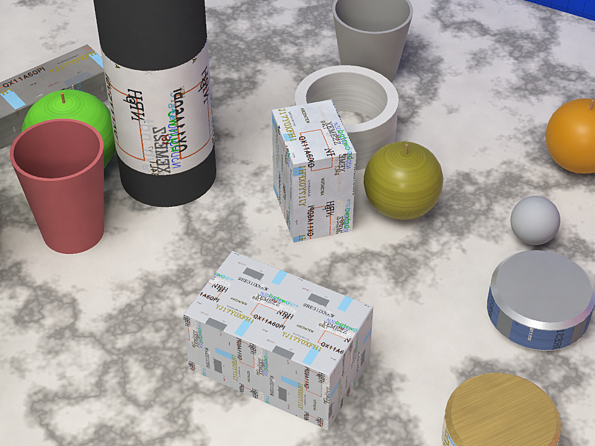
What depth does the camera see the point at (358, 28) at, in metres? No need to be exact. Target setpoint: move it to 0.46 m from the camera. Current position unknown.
1.17 m.

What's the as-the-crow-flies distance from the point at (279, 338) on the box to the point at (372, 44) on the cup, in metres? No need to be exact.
0.37 m.

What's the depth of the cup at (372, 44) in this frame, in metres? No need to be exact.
1.1 m.

